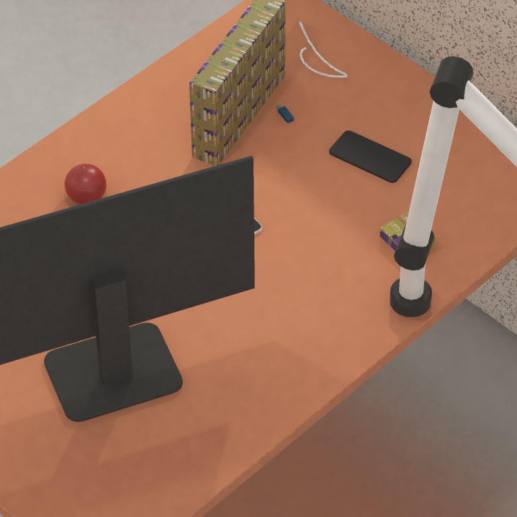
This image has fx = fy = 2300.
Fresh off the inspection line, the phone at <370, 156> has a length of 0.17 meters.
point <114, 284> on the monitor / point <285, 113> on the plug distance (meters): 0.87
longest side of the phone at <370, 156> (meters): 0.17
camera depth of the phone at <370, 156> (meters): 5.03
